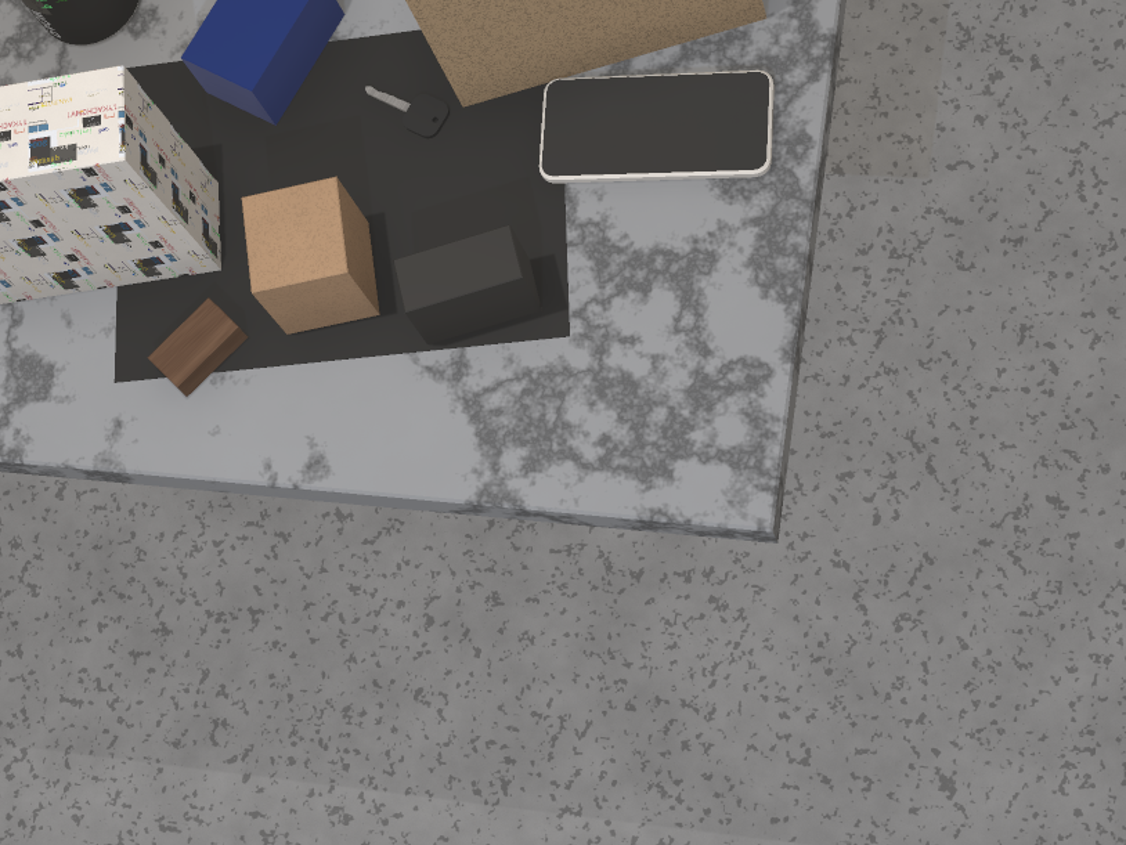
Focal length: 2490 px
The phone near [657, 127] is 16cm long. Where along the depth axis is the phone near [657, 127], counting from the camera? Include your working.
Real span = 16.0 cm (your figure)
Endpoints: (541, 130), (772, 123)
Span in the image = √((772 - 541)² + (130 - 123)²) = 231 px
Distance from the camera = focal length · real span / span in the image = 2490 · 16.0 / 231 = 172.5 cm
